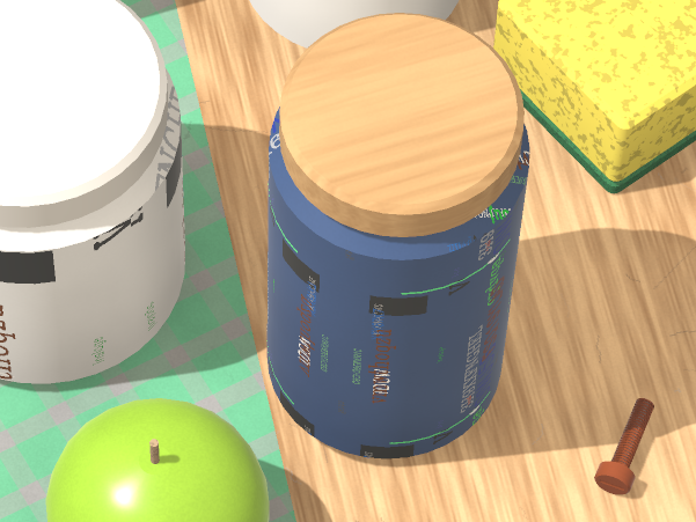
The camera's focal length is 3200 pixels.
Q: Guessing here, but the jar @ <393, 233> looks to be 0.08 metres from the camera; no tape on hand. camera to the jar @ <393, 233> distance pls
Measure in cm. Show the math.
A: Physical size ≈ 7.0 cm
Opposite edges: (268, 225), (518, 246)
Size in the image = √((518 - 268)² + (246 - 225)²) = 251 px
Distance = focal length · physical size / size in the image = 3200 · 7.0 / 251 = 89.2 cm
